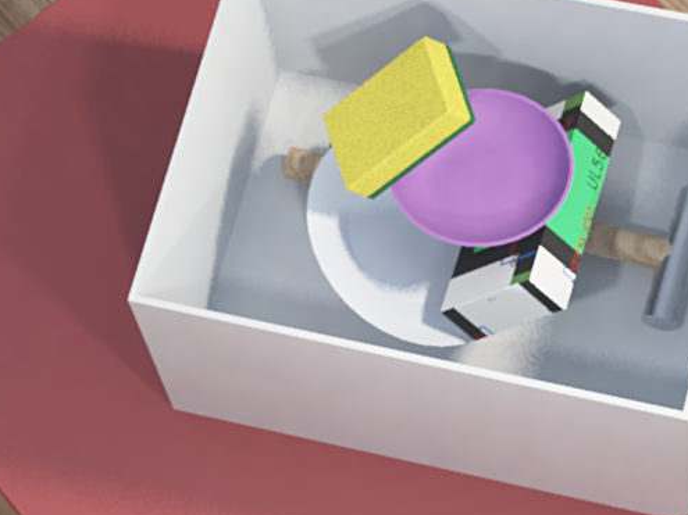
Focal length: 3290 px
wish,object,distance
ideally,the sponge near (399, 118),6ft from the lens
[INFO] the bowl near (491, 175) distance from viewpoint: 8ft
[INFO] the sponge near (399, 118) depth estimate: 7.8ft
